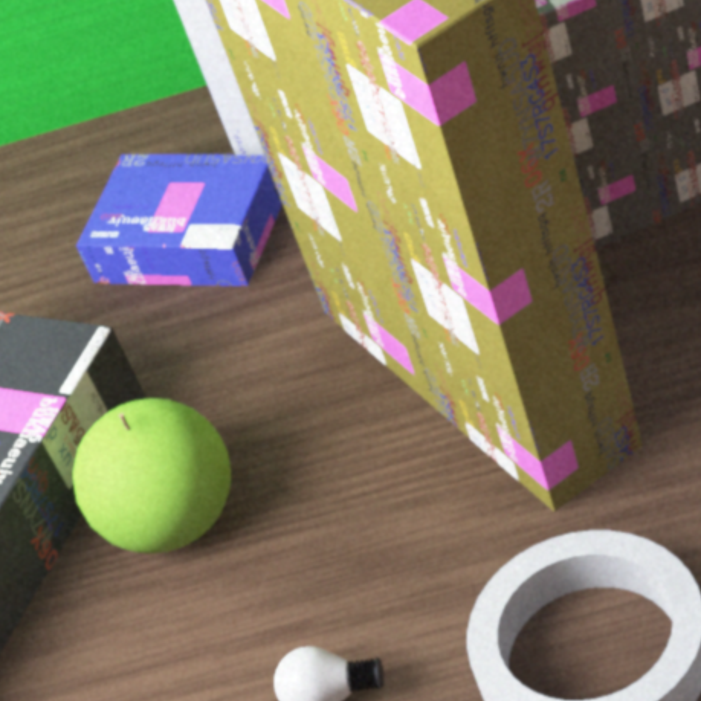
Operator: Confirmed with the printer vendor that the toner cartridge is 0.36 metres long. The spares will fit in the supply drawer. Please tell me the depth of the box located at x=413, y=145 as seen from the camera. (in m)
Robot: 0.819
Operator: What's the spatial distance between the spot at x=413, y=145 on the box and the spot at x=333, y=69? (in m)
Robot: 0.053
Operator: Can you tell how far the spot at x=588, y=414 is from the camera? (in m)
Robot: 0.924
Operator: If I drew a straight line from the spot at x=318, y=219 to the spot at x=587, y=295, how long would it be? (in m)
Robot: 0.163
